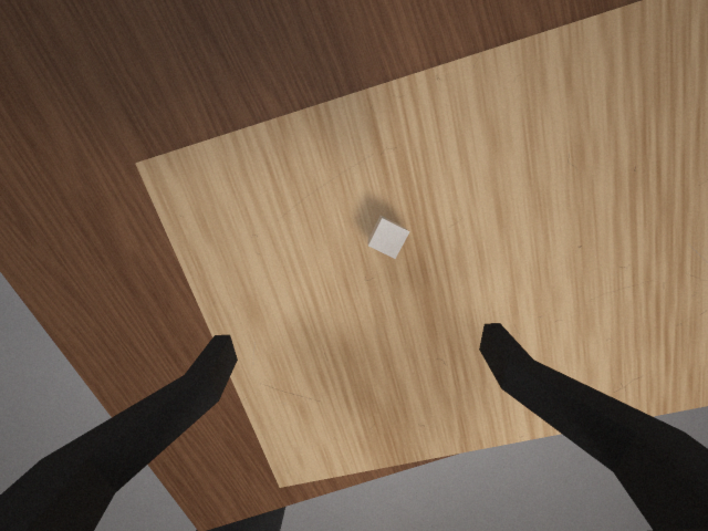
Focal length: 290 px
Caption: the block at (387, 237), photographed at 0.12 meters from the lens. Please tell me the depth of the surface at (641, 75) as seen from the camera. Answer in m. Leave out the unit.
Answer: 0.113
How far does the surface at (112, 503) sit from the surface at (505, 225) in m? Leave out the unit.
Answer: 1.265
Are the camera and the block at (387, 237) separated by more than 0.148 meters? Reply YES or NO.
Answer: NO
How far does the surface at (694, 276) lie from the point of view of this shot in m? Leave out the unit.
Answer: 0.134
